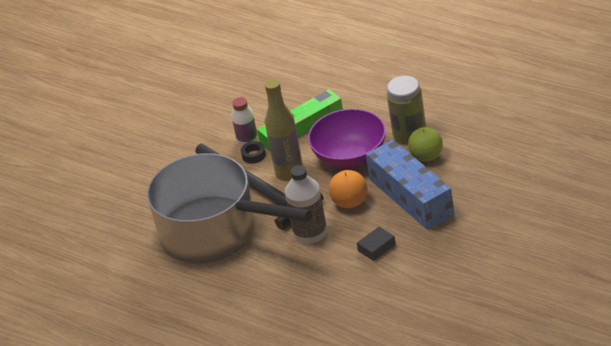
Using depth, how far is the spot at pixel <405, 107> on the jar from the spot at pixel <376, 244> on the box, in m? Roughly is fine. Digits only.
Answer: 0.3
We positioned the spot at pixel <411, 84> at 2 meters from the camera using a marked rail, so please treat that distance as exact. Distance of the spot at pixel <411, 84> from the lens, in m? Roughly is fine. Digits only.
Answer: 2
